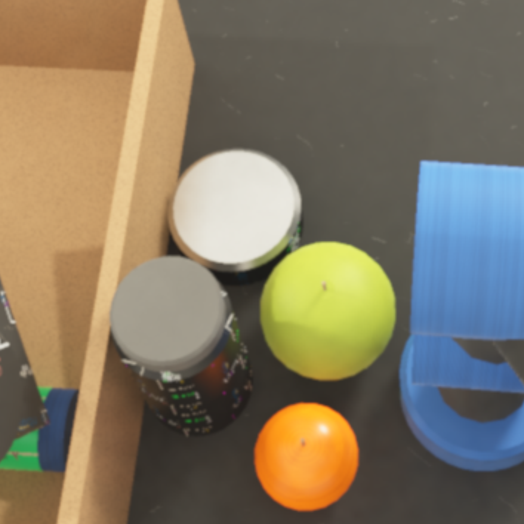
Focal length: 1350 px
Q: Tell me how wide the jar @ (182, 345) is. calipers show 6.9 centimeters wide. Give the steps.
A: Actual size ≈ 6.9 cm (as stated)
Answer: 6.9 cm
